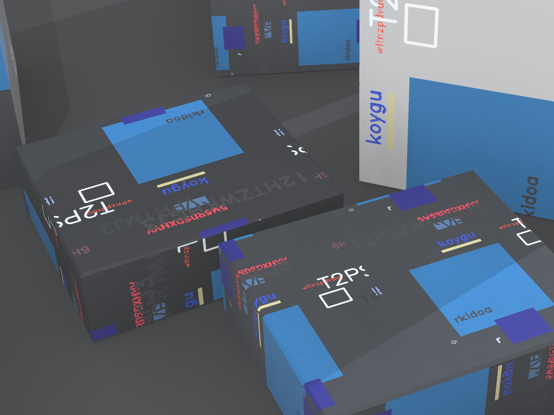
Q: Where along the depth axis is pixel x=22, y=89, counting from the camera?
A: 17.9in.
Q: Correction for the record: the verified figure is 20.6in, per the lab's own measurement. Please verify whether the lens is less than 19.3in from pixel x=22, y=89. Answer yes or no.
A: No.
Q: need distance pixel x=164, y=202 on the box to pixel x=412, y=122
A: 3.9in.
